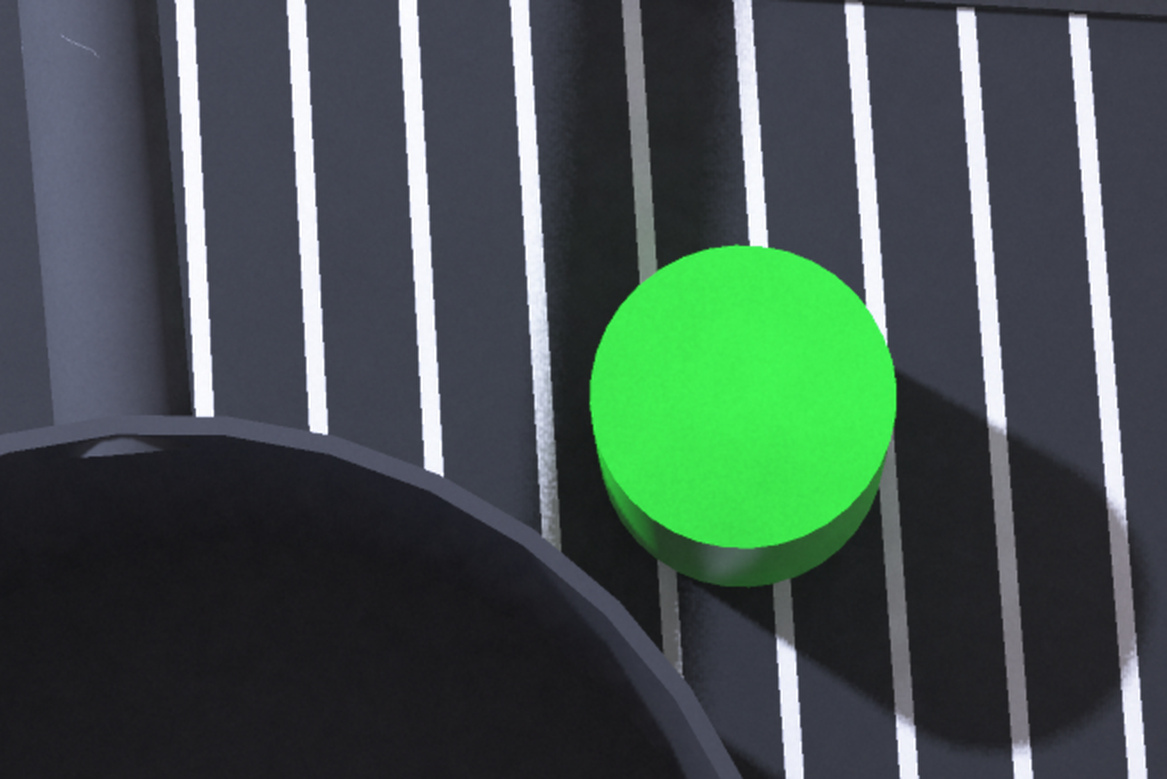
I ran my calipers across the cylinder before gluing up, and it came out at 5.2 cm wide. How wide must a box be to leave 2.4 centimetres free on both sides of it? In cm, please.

10 centimetres

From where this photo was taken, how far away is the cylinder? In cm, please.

77.8 centimetres

